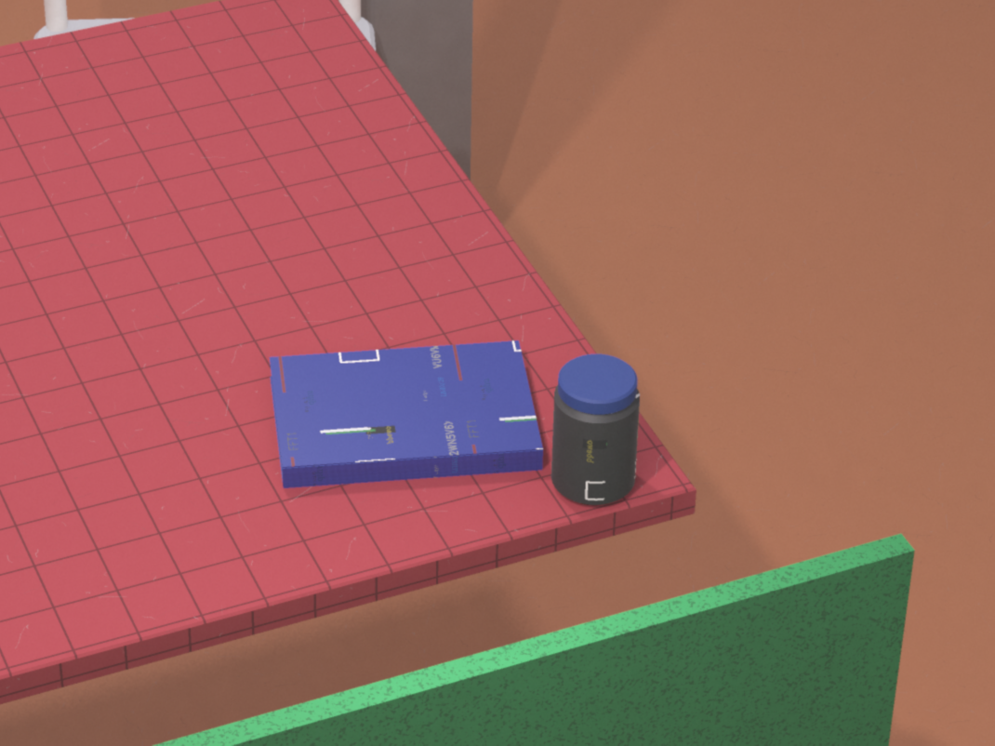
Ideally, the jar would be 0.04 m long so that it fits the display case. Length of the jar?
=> 0.12 m end to end.
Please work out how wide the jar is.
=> Around 0.07 m, I'd say.
